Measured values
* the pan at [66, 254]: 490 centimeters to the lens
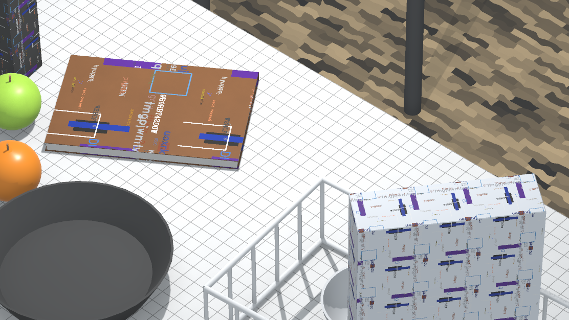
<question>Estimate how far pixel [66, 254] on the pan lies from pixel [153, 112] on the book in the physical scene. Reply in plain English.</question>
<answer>The segment joining pixel [153, 112] on the book and pixel [66, 254] on the pan has a length of 36 centimeters.</answer>
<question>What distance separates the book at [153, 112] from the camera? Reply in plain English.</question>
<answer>The distance between the lens and the book at [153, 112] is 513 centimeters.</answer>
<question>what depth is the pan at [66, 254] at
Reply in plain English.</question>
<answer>The z-distance from the camera to the pan at [66, 254] is 490 centimeters.</answer>
